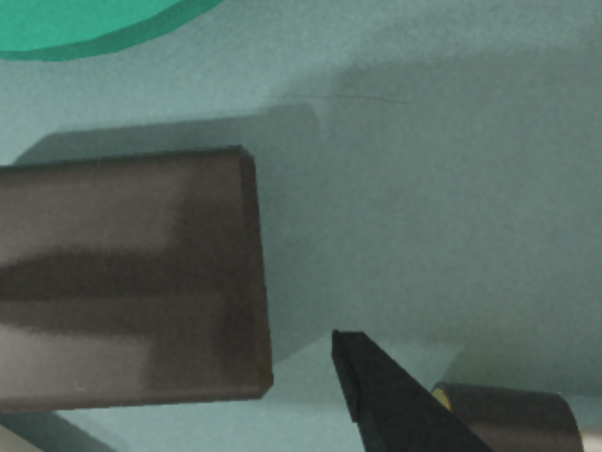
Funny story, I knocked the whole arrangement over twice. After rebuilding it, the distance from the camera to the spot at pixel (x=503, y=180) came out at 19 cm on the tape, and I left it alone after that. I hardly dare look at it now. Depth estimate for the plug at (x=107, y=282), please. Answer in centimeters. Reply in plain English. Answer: Along the camera's viewing axis, the plug at (x=107, y=282) is 16.7 cm out.
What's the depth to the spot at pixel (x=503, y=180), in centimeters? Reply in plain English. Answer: The range from the camera to the spot at pixel (x=503, y=180) is 19 cm.
